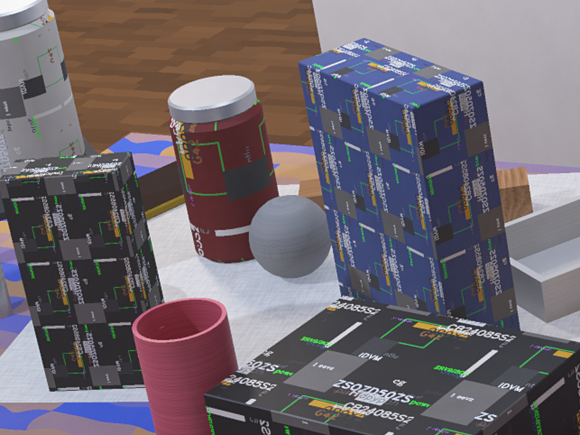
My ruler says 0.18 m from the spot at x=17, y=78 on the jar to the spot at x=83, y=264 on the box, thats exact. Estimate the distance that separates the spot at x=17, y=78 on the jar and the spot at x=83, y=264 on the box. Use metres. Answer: 0.18 m
